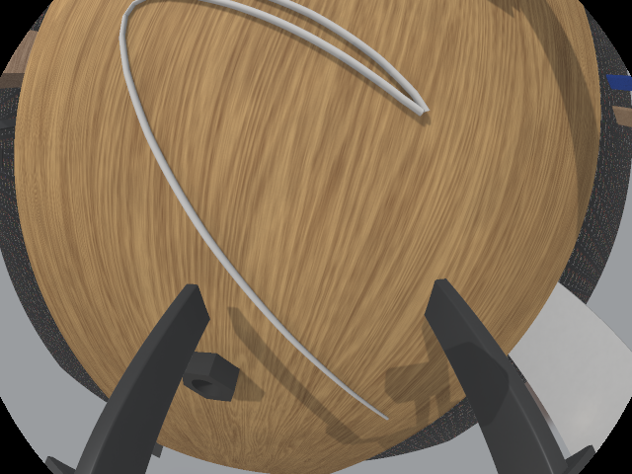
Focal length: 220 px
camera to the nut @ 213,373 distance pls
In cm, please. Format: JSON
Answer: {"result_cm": 11.4}
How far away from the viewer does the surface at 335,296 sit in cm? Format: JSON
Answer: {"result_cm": 11.2}
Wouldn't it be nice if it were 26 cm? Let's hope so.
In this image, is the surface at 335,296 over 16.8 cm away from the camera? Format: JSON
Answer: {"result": false}
